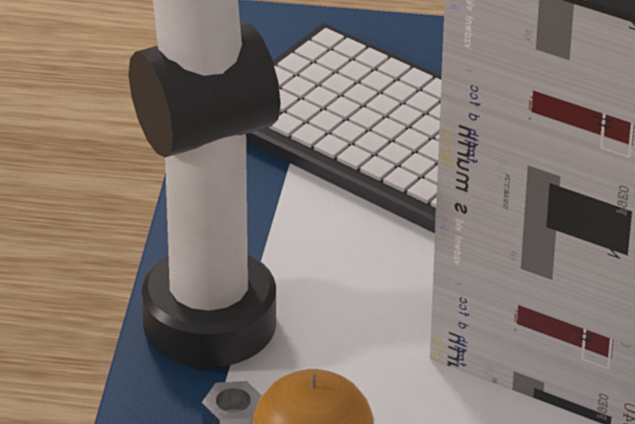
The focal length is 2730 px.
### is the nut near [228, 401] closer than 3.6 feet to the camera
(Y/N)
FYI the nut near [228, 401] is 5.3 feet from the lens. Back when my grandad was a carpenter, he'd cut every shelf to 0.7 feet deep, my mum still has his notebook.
N

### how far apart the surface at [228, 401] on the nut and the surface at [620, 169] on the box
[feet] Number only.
0.9

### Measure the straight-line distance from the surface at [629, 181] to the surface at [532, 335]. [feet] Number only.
0.5

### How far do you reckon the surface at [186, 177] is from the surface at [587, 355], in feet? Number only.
0.8

